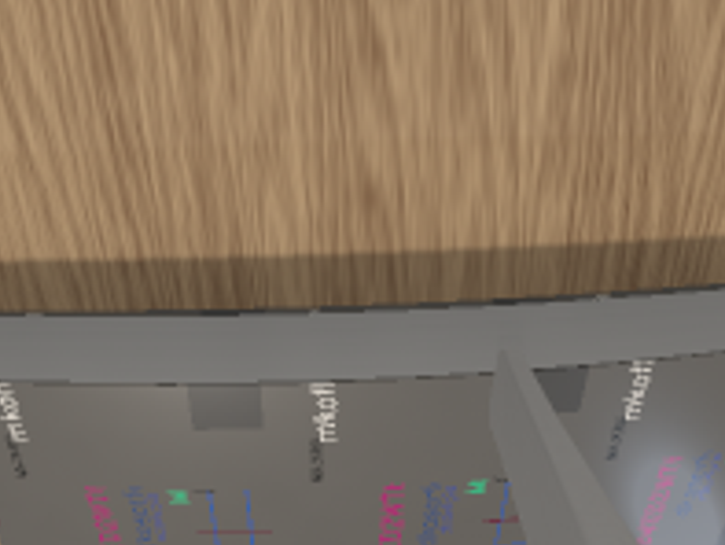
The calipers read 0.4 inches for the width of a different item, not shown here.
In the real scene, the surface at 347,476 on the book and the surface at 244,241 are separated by 2.5 inches, point to point.
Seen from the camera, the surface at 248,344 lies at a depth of 7.5 inches.
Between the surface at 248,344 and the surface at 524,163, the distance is 3.1 inches.
